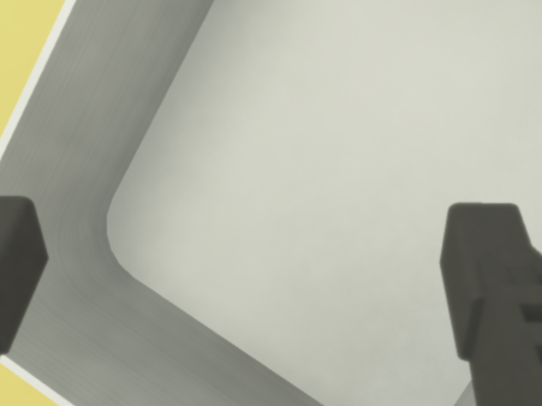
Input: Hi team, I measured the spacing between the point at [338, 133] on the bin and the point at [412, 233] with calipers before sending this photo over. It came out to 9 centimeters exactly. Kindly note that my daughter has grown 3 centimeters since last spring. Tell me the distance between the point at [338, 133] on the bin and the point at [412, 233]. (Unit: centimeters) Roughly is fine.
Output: 9 centimeters
